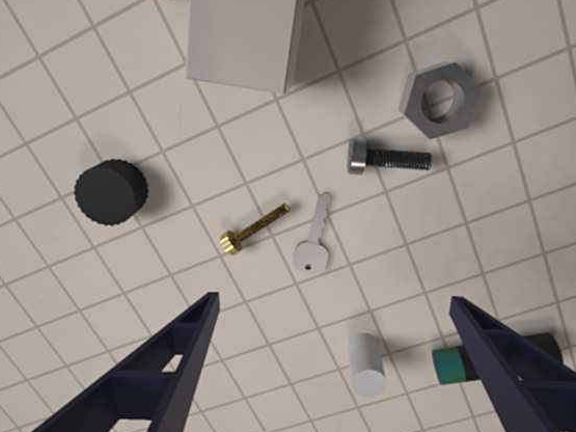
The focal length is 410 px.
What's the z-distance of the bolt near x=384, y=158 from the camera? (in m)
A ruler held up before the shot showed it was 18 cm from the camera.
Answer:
0.18 metres
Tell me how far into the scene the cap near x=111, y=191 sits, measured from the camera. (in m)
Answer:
About 0.19 metres
